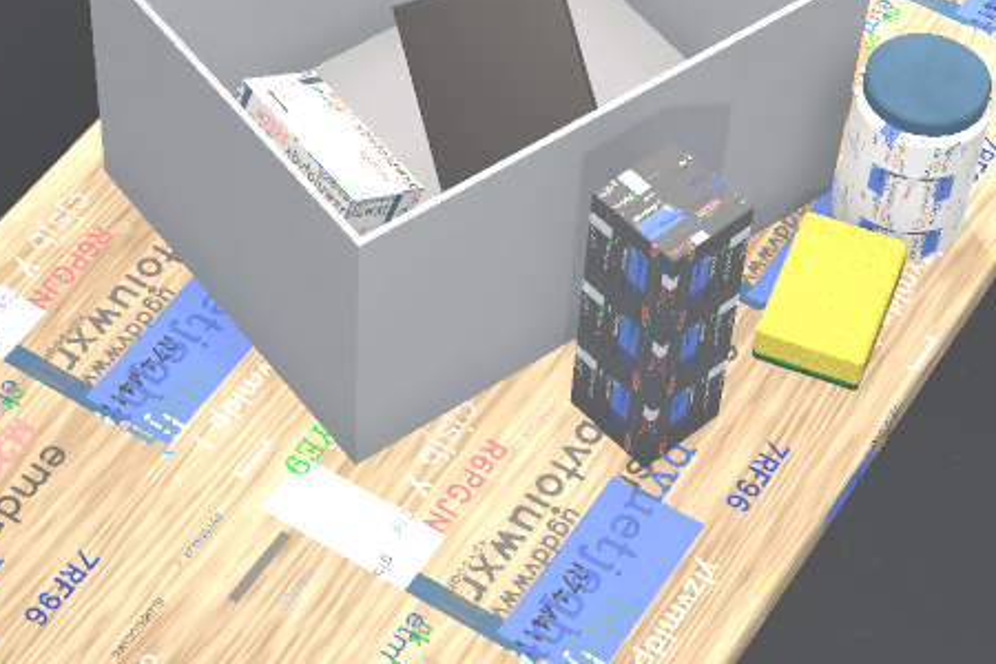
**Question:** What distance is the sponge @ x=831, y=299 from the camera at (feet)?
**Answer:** ~6.2 ft

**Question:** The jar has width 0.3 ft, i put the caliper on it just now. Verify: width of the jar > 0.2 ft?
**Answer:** Yes

